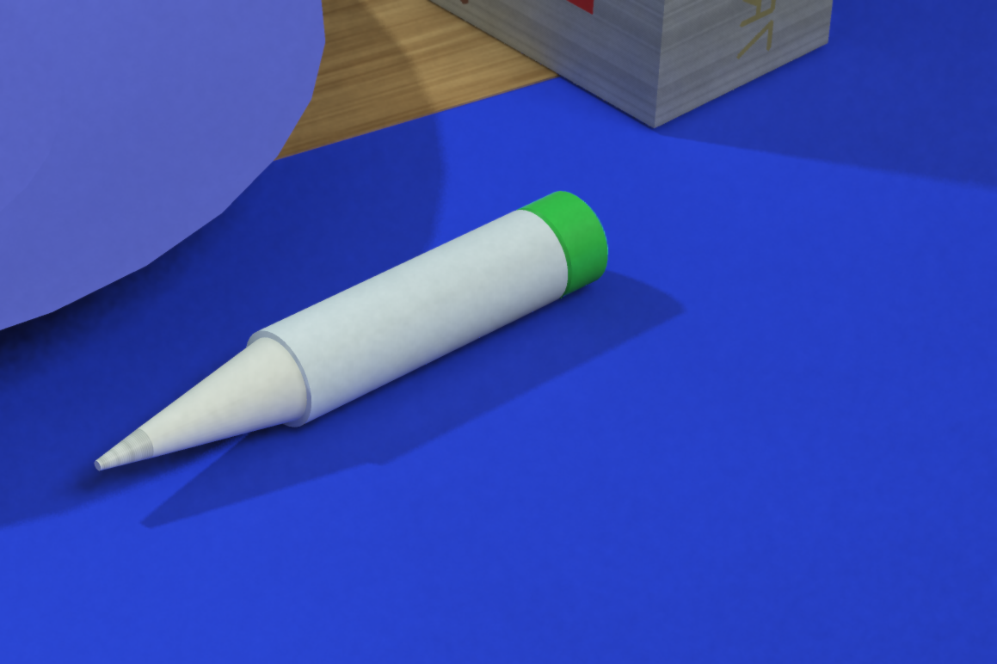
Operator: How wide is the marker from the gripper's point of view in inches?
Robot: approximately 0.7 in
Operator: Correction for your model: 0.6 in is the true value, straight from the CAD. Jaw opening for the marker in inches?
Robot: 0.6 in
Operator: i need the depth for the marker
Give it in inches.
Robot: approximately 20.7 in
